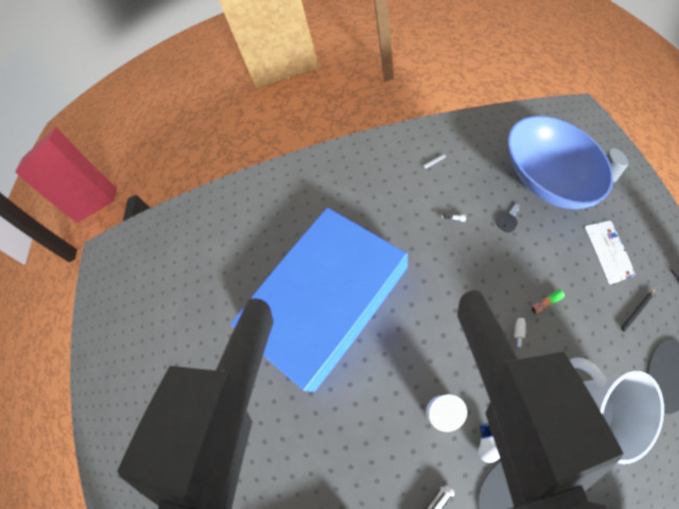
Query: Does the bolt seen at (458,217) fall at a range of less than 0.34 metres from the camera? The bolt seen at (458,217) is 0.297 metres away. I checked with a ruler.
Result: Yes
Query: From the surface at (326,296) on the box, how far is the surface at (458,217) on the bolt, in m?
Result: Roughly 0.153 metres
